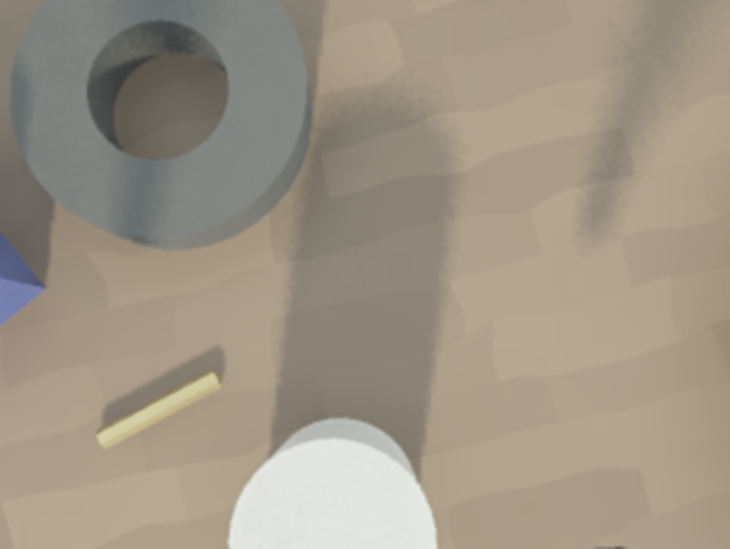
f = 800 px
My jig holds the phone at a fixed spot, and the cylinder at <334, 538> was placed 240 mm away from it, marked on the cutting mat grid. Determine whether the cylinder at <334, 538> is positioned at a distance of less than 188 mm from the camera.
Nope.
